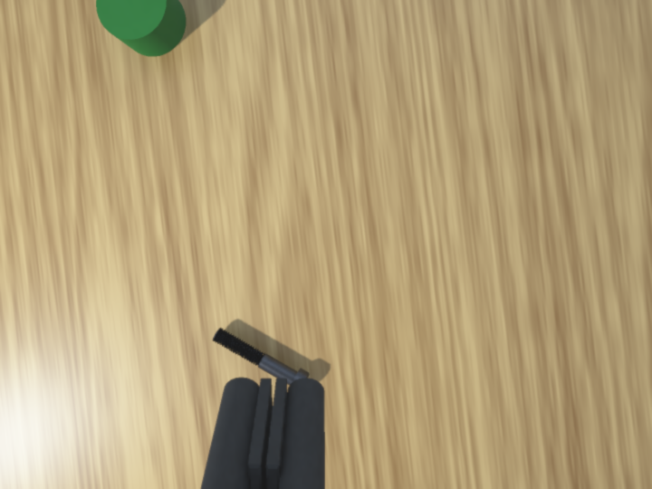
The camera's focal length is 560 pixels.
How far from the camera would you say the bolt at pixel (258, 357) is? about 27.3 centimeters
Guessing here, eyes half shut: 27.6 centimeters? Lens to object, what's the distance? about 27.3 centimeters
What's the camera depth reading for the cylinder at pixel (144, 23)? about 25.9 centimeters
